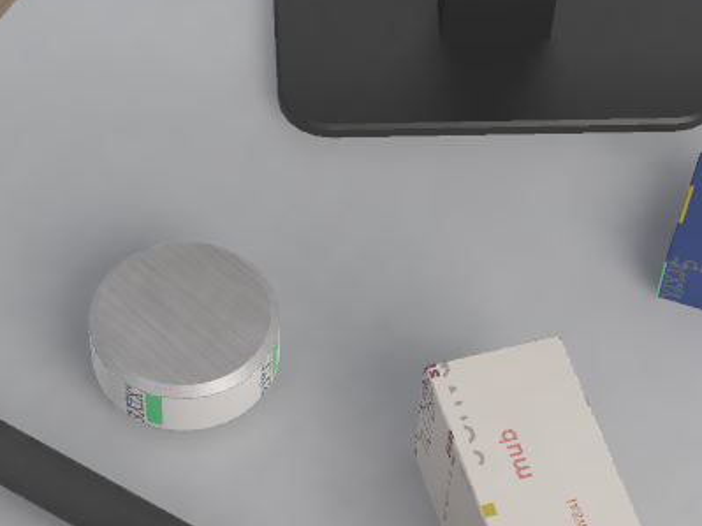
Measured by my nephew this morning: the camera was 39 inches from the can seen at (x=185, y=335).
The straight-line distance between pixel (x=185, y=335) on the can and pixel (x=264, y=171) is 5.1 inches.
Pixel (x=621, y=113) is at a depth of 43.6 inches.
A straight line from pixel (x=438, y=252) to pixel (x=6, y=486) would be 9.3 inches long.
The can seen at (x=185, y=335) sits 39 inches from the camera.
